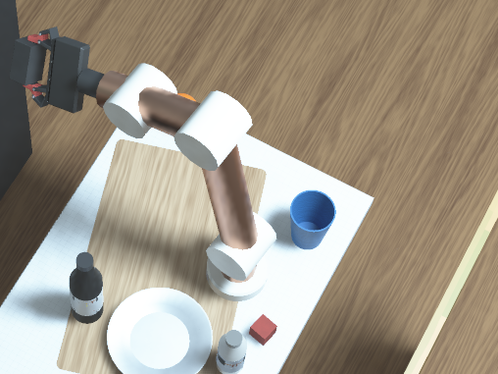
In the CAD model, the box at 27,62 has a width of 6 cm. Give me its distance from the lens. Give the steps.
Actual size = 6.0 cm (as stated)
Opposite edges: (13, 58), (44, 63)
Apparent size = sqrt((44 - 13)^2 + (63 - 58)^2) = 31 px
Focal length: about 1620 px
Distance from the camera = focal length * actual size / apparent size = 1620 * 6.0 / 31 = 313.5 cm
